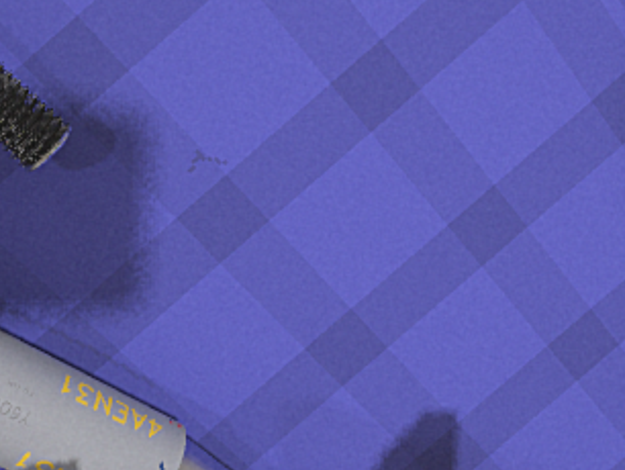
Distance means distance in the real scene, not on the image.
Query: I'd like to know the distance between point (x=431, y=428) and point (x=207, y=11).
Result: 72 millimeters
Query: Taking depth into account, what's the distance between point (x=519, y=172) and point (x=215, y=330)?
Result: 49 millimeters
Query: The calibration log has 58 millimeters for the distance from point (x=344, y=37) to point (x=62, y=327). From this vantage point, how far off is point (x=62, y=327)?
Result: 153 millimeters
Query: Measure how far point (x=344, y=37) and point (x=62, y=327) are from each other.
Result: 58 millimeters
